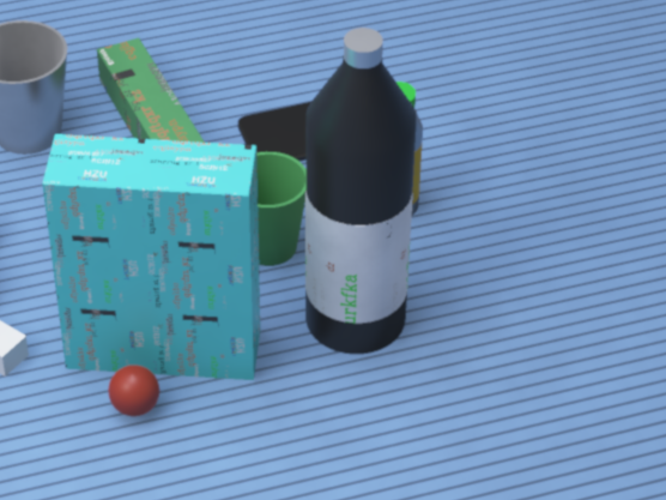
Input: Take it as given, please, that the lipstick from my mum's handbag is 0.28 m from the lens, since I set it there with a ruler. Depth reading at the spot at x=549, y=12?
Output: 2.05 m
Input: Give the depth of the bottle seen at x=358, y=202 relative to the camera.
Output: 1.59 m
